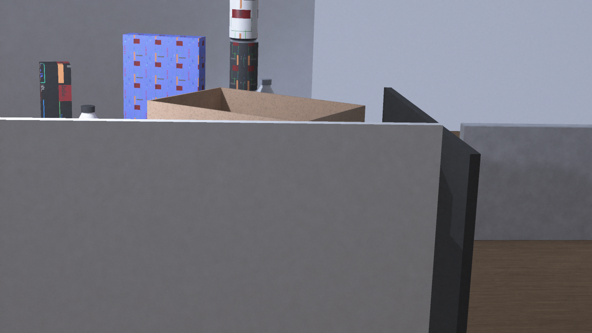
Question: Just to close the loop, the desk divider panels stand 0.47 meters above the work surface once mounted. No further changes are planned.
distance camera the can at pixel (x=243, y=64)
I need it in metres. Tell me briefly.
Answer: 2.12 meters from the camera.

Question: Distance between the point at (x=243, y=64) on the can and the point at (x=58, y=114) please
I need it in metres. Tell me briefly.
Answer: Looks like 0.44 meters.

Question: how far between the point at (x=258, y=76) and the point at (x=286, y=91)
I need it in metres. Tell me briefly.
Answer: Somewhere around 0.37 meters.

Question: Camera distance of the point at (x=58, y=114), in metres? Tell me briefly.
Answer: Roughly 2.09 meters from the viewpoint.

